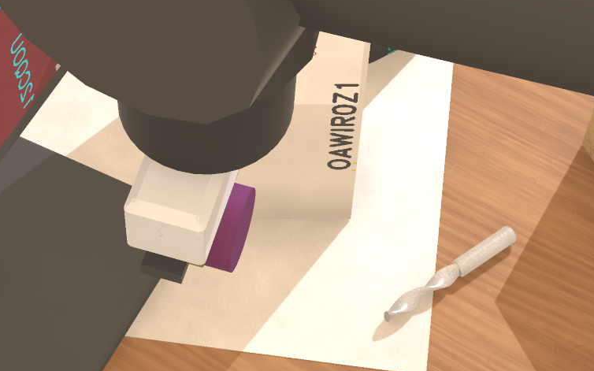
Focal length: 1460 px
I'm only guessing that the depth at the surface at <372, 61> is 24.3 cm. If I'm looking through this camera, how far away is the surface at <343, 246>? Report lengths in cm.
78.5 cm
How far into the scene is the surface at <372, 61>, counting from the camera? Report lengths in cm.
85.1 cm
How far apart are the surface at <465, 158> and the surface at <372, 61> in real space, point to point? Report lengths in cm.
8.3 cm
